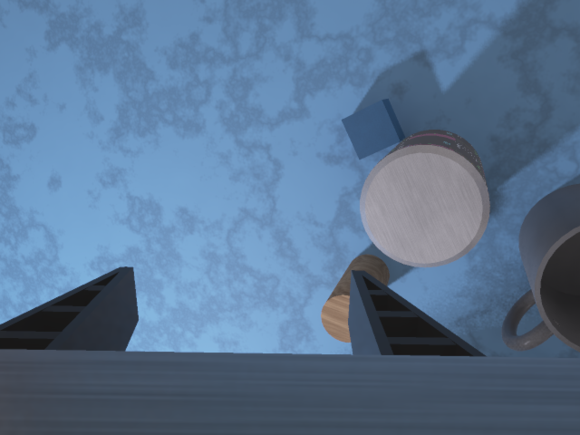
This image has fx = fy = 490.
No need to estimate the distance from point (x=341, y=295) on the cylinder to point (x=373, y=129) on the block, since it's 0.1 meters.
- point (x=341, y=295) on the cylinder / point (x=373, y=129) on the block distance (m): 0.1
